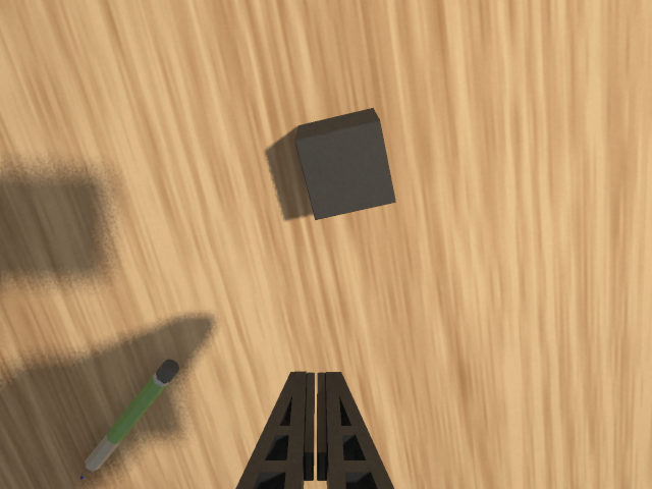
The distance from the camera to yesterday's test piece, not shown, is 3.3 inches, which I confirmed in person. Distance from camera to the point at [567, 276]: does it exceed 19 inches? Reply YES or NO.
NO
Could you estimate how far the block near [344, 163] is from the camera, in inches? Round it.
8
